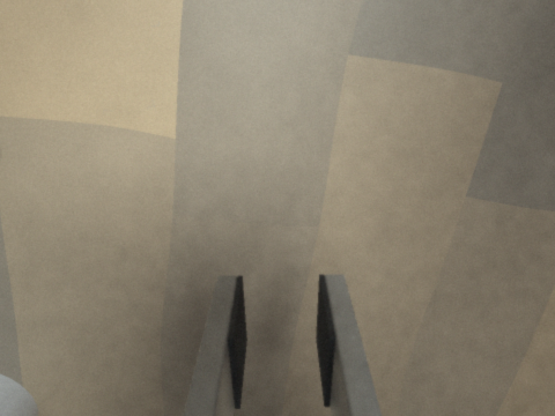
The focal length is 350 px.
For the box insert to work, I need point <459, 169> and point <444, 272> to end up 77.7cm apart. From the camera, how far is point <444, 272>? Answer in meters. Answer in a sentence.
The camera is 0.154 m from point <444, 272>.
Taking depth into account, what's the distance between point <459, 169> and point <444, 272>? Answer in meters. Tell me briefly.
approx 0.046 m
